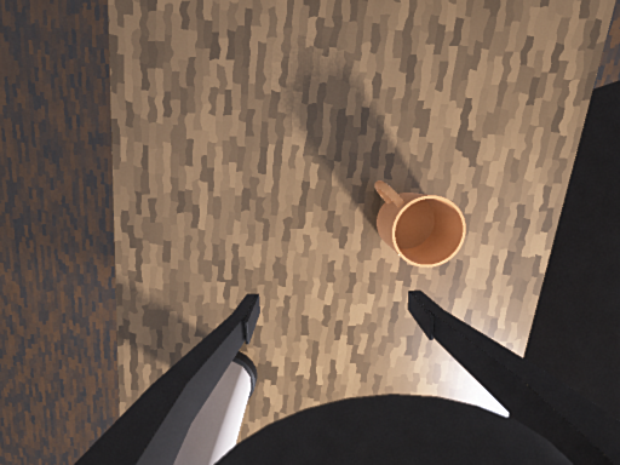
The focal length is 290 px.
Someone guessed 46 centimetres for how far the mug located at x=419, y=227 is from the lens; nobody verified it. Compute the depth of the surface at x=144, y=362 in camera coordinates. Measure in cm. I'd say 45.7 cm.
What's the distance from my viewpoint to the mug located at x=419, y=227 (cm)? Depth: 40.8 cm.
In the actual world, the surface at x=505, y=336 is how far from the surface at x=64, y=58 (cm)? I get 152.8 cm.
